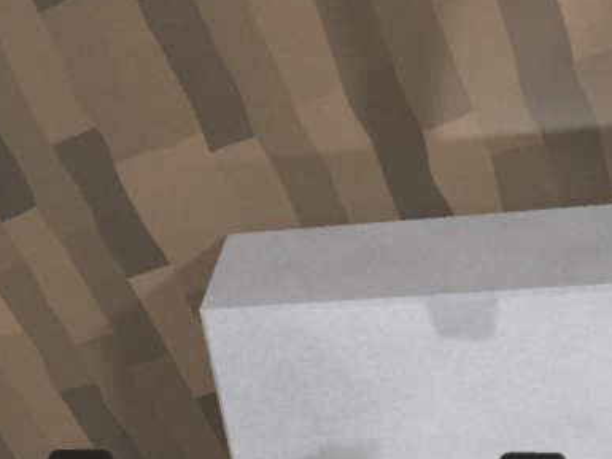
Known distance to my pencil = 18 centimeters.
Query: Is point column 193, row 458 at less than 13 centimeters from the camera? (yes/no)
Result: No
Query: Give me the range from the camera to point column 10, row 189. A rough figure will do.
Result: About 16 centimeters
